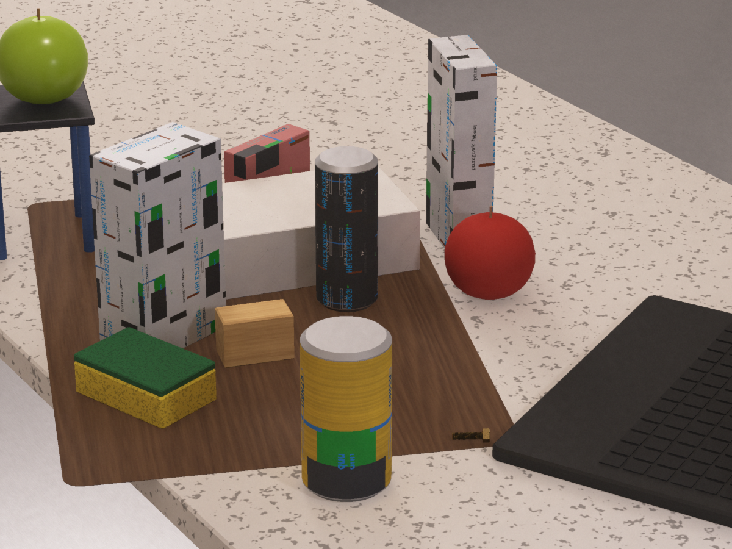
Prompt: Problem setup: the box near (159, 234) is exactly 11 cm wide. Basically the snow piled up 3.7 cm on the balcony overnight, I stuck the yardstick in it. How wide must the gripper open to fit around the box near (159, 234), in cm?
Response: 11 cm

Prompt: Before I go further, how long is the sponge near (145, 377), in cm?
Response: 11 cm

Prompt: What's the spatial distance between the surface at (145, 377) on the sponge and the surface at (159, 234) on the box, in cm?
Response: 13 cm

